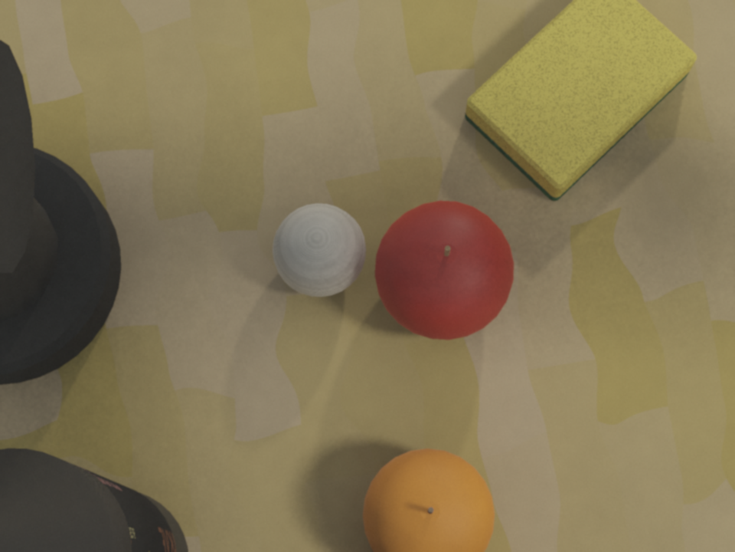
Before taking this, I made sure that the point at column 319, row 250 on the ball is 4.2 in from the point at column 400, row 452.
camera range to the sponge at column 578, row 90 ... 25.5 in
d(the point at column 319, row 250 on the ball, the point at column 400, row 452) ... 4.2 in
